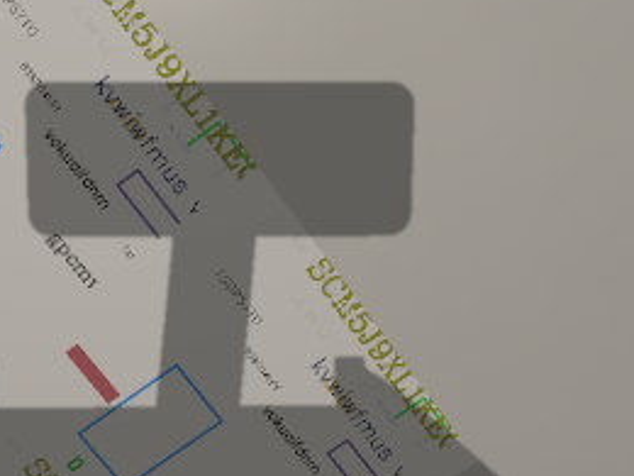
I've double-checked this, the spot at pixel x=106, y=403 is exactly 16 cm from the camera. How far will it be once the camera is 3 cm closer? 13 cm
